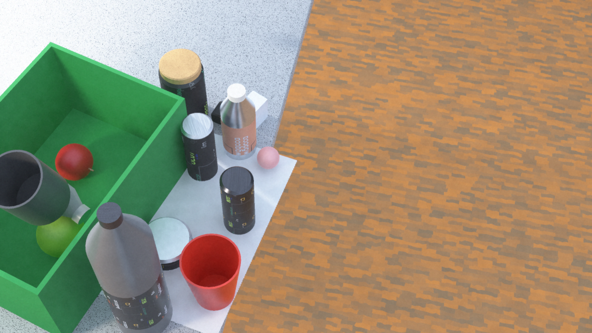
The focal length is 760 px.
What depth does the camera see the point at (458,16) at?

278.4 centimeters

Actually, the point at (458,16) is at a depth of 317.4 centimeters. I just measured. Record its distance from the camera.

317.4 centimeters

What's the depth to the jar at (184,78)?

145.5 centimeters

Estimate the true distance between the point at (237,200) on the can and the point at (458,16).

210.3 centimeters

